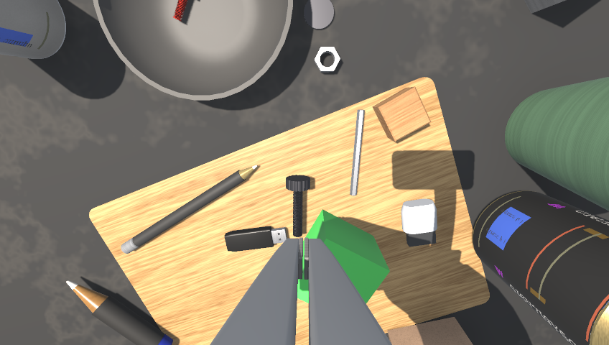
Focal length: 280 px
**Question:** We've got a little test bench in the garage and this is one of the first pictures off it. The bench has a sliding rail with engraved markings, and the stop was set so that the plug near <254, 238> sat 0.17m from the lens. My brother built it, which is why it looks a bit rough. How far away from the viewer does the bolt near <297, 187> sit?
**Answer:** 0.153m

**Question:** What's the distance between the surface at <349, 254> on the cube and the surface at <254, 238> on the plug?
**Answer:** 0.062m

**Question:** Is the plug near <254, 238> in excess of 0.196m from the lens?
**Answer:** nope

